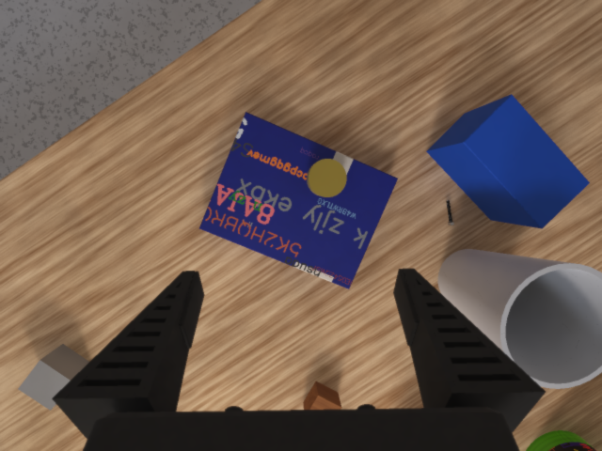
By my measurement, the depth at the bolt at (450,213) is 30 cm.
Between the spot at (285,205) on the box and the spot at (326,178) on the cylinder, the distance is 4.1 cm.
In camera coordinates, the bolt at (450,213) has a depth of 30 cm.
